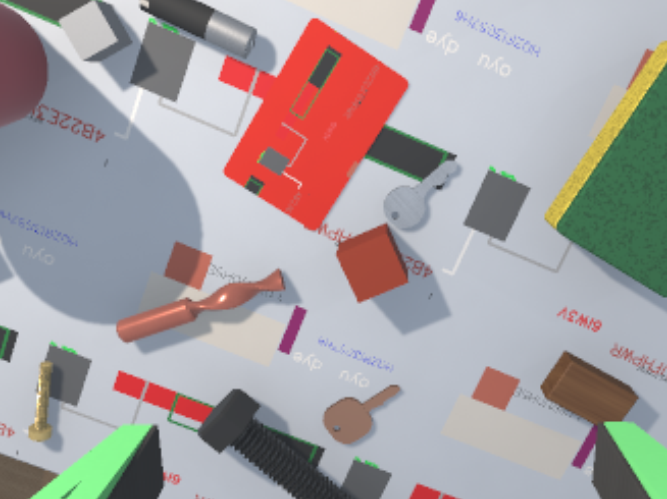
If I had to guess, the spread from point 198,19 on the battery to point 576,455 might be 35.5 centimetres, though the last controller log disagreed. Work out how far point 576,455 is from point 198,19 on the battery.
They're about 29.2 centimetres apart.
